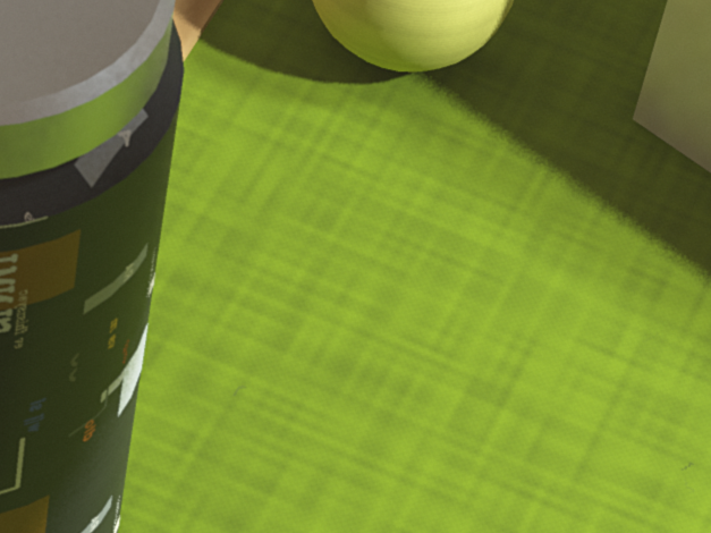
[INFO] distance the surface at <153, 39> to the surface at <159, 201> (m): 0.04
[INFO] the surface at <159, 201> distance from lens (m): 0.49
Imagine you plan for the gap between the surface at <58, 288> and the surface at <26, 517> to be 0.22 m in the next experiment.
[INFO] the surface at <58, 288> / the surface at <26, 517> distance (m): 0.06
